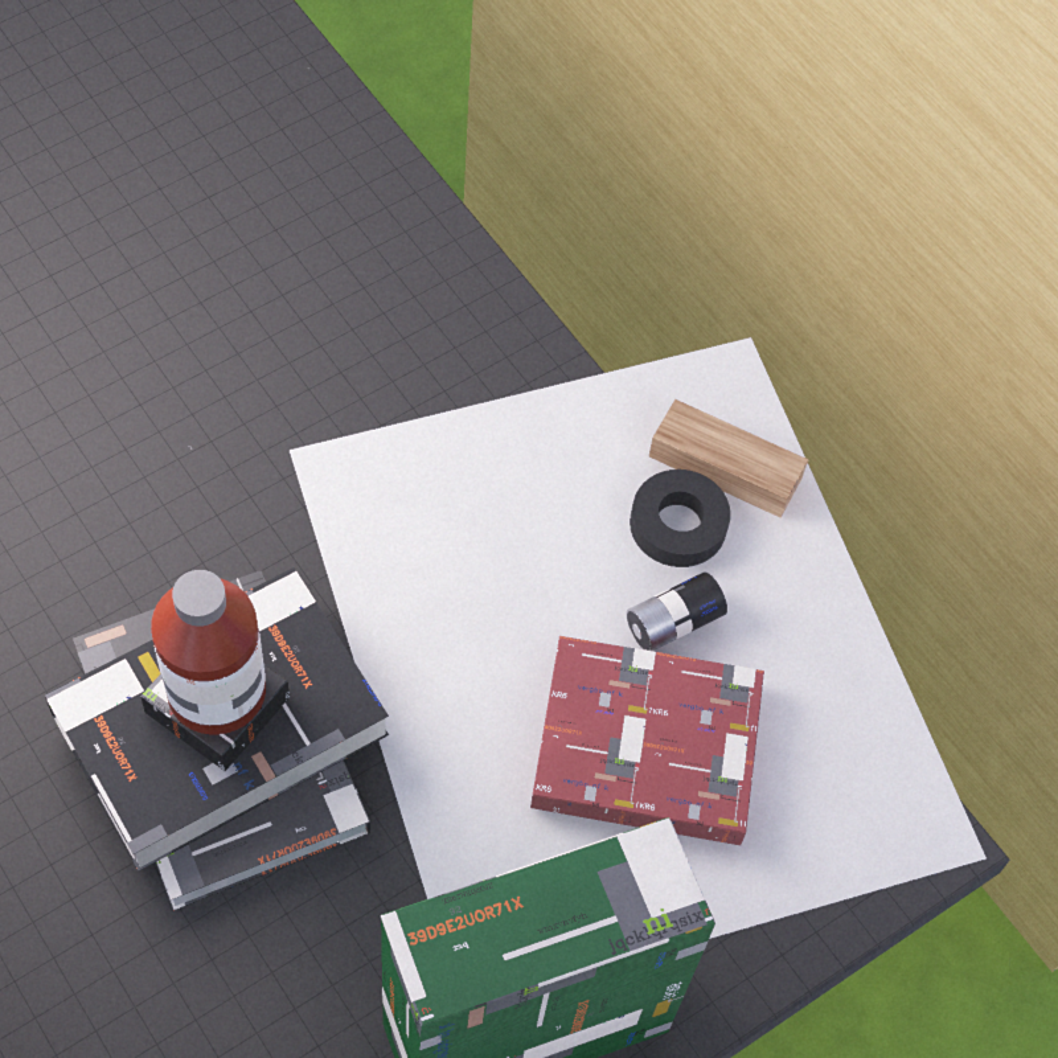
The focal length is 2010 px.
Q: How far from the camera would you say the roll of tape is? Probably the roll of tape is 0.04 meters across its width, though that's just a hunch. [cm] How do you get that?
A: Physical size: about 6.7 cm
Edge pixels: (633, 506), (726, 530)
Apparent size = sqrt((726 - 633)^2 + (530 - 506)^2) = 96 px
Distance from the camera = focal length * physical size / apparent size = 2010 * 6.7 / 96 = 140.3 cm
